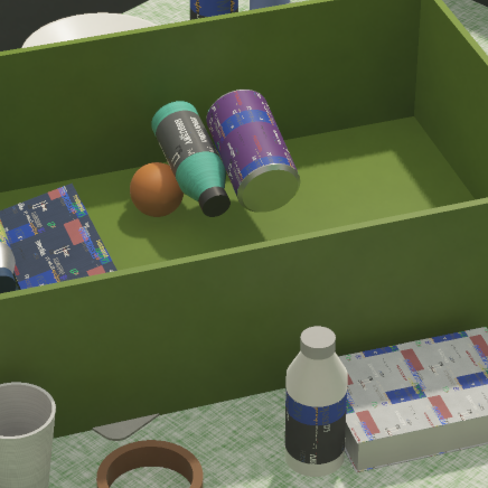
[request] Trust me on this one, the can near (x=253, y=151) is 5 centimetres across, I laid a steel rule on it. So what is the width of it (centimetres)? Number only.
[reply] 5
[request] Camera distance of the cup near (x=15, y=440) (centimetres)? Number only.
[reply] 136
